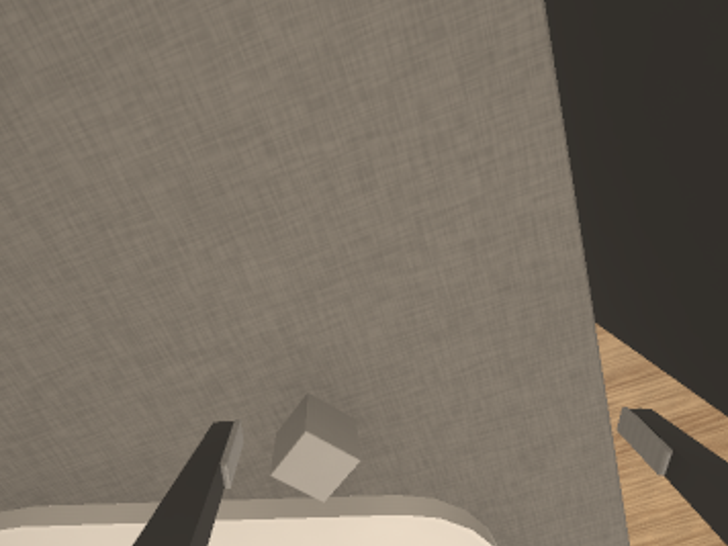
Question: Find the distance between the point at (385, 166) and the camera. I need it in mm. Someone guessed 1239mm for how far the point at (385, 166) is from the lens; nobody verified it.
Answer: 166mm

